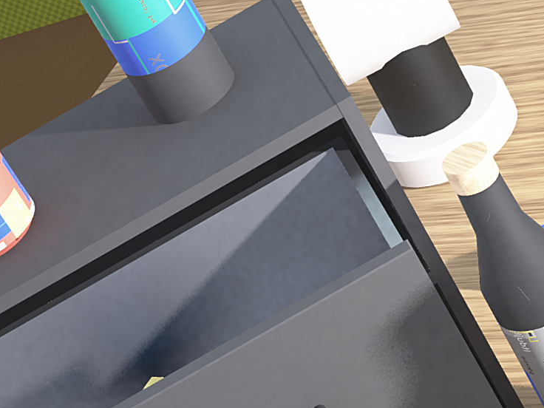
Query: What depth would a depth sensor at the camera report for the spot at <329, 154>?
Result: Roughly 1.3 m
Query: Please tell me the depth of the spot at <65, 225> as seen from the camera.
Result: Roughly 1.303 m
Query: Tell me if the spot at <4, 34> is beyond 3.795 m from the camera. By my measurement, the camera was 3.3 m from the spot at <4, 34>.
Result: No
